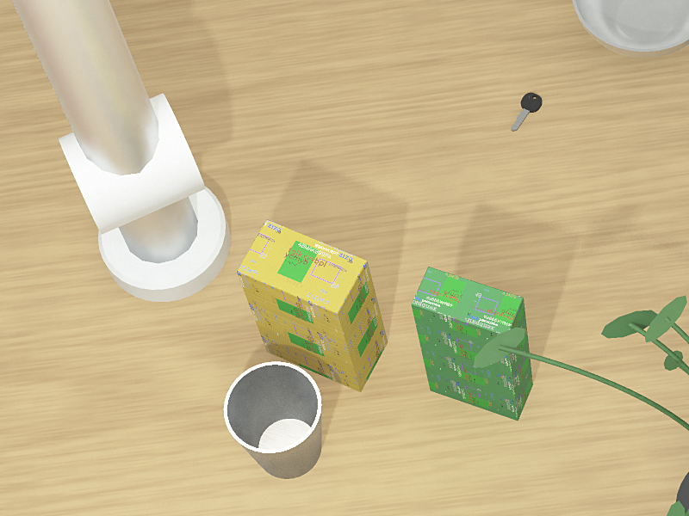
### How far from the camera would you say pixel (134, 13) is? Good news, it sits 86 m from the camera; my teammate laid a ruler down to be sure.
It looks closer to 2.15 m, so I'd double-check that 86 m.

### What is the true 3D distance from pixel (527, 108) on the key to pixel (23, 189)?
0.5 m

